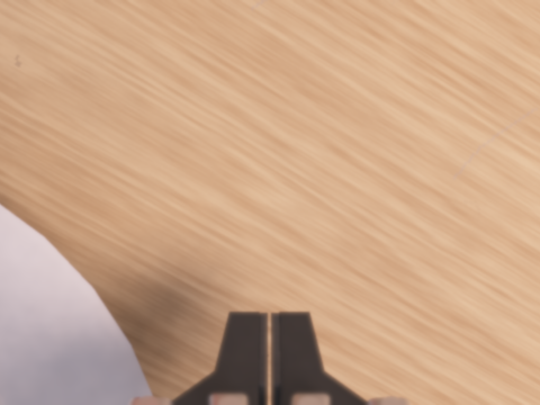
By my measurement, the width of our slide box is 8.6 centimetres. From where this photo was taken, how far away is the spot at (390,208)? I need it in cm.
About 17 centimetres.
